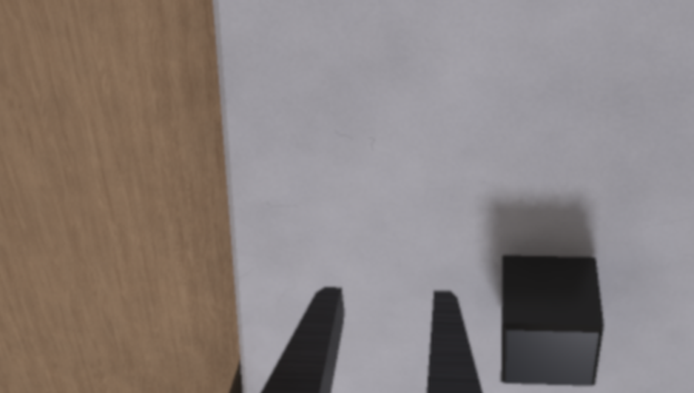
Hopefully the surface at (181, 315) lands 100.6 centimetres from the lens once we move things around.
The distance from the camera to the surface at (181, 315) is 184 centimetres.
